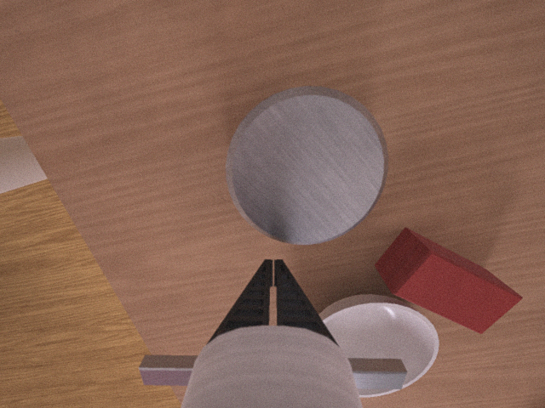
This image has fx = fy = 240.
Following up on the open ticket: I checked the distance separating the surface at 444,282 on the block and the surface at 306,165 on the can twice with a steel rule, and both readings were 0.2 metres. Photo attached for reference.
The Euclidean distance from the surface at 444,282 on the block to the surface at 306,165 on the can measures 0.2 metres.
